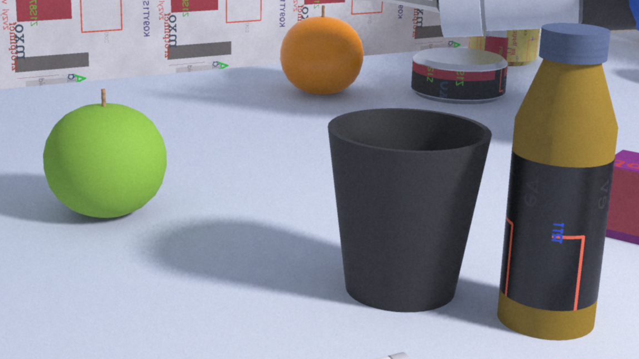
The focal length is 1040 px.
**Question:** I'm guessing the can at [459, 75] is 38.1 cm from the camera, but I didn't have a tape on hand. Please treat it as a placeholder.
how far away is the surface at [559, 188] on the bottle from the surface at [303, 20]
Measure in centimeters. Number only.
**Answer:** 48.5

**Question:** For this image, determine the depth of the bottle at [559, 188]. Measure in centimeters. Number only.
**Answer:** 45.9

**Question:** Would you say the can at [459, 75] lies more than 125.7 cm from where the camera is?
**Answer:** no

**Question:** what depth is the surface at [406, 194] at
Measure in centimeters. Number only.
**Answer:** 47.7

